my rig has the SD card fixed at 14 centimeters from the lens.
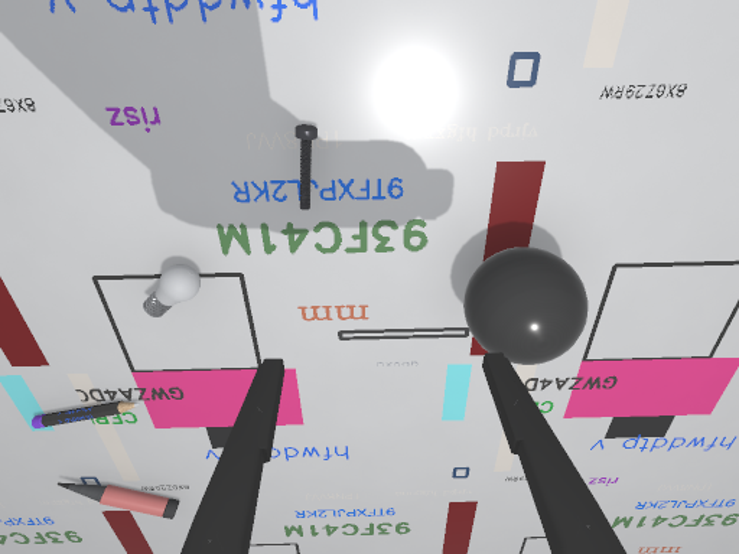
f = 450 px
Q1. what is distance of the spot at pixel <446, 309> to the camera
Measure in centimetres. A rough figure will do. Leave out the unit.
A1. 30

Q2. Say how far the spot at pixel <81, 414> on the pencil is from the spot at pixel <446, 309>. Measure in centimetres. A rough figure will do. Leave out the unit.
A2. 28

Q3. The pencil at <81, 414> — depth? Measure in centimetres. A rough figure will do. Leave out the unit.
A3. 33

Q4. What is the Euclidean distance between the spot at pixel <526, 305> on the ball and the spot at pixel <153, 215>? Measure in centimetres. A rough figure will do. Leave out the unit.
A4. 21

